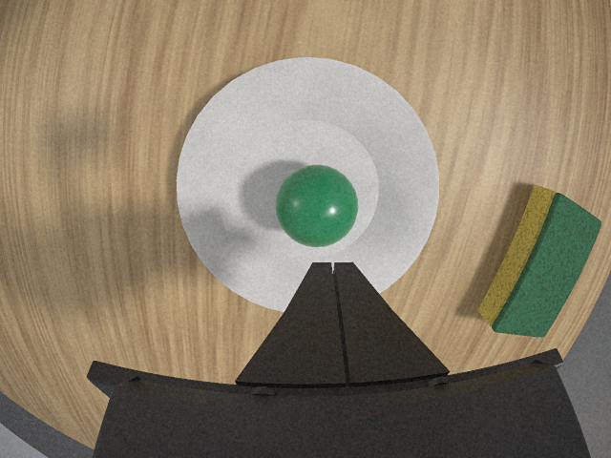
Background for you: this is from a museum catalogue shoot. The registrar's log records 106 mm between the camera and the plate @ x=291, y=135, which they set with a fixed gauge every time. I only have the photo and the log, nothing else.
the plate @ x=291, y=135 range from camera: 106 mm
